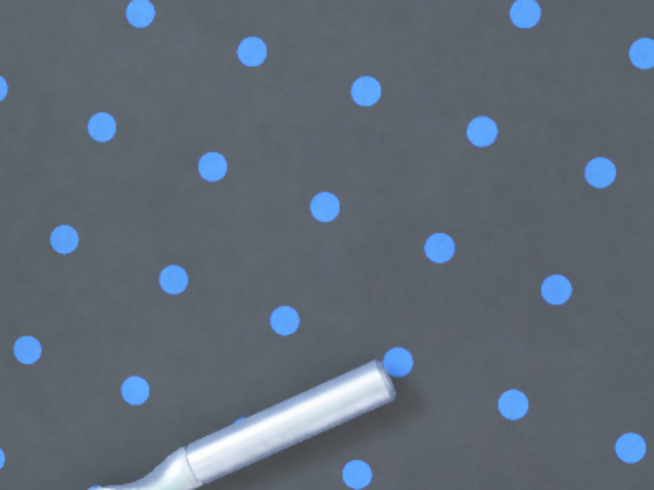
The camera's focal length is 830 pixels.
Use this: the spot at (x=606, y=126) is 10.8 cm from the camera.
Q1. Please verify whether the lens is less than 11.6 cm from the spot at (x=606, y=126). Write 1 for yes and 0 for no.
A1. 1

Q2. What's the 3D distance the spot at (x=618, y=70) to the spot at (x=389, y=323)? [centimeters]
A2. I get 4.4 cm.

